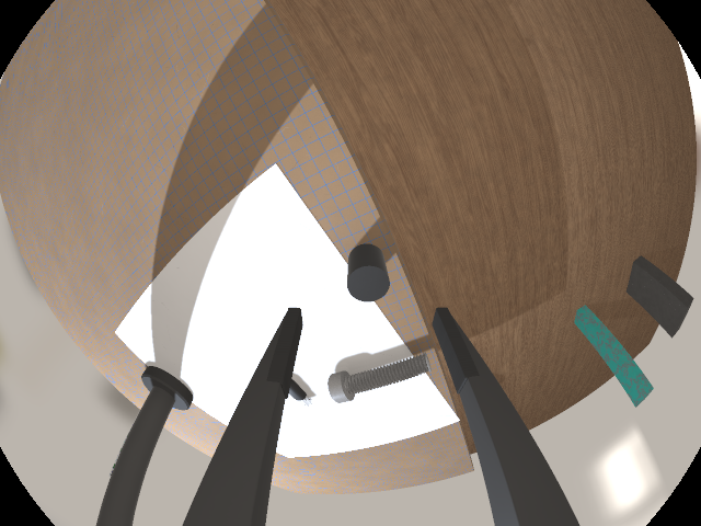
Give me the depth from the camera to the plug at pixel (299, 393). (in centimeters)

23.6 cm

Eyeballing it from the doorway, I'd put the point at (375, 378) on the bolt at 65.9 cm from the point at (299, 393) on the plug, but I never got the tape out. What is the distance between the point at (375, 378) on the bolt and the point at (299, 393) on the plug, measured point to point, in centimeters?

9.2 cm

